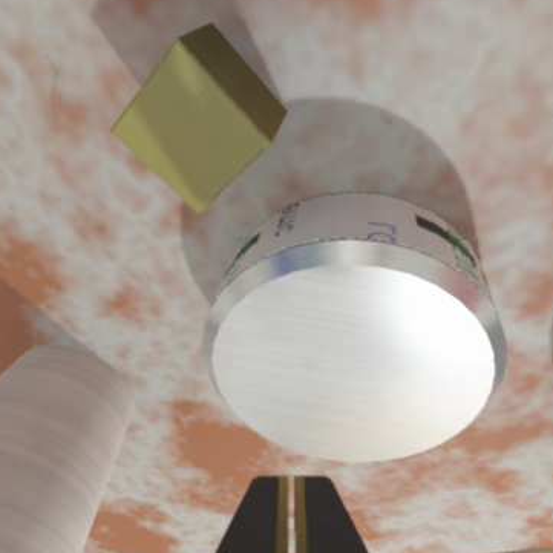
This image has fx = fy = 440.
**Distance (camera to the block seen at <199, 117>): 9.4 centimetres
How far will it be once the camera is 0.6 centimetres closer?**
8.8 centimetres.

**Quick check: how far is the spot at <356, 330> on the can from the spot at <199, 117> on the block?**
5.7 centimetres.

